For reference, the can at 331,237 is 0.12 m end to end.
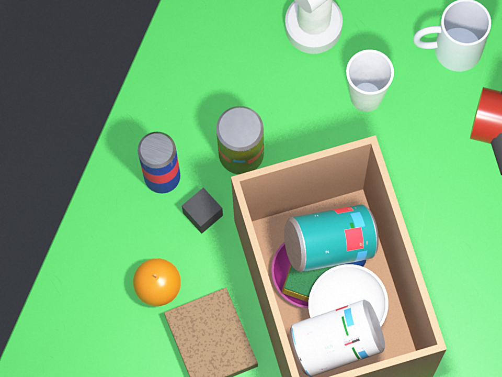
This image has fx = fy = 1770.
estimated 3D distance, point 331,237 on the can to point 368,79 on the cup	0.33 m.
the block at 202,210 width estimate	0.04 m.
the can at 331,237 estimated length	0.12 m.
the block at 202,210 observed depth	2.4 m.
